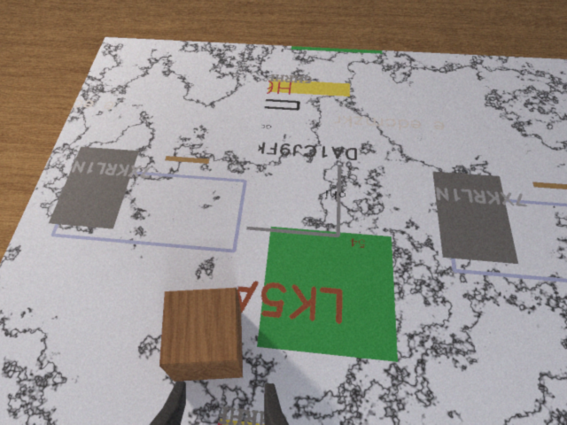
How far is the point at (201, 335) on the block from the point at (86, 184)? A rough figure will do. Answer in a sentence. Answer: The distance from the point at (201, 335) on the block to the point at (86, 184) is 20 centimeters.
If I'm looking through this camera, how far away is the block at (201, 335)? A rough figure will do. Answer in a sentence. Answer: The range from the camera to the block at (201, 335) is 27 centimeters.
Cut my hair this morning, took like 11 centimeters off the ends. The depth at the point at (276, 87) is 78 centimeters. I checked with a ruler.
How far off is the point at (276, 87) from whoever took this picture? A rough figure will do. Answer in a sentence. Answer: The distance between the lens and the point at (276, 87) is 78 centimeters.
